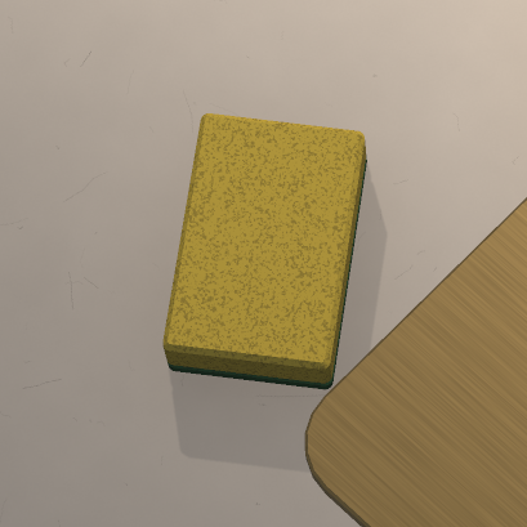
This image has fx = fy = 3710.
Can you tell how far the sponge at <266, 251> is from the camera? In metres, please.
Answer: 1.36
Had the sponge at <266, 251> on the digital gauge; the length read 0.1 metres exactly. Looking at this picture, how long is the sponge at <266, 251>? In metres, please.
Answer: 0.1
